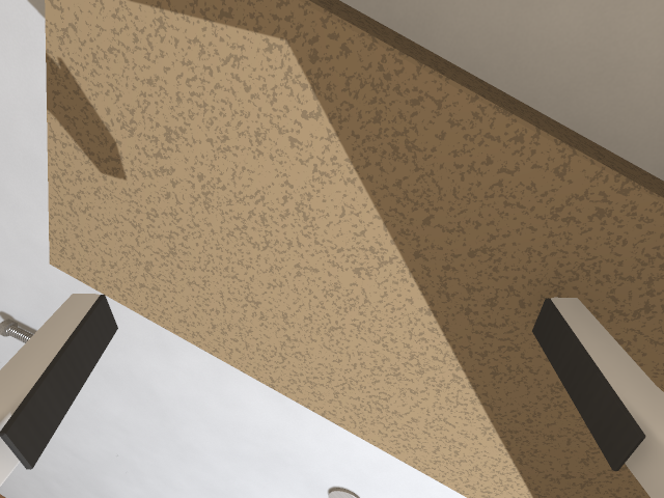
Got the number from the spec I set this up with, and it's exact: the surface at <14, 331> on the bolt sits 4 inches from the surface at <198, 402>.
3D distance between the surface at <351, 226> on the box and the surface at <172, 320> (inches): 2.9
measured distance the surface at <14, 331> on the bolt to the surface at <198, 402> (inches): 4
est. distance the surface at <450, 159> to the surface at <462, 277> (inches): 1.1
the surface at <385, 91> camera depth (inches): 3
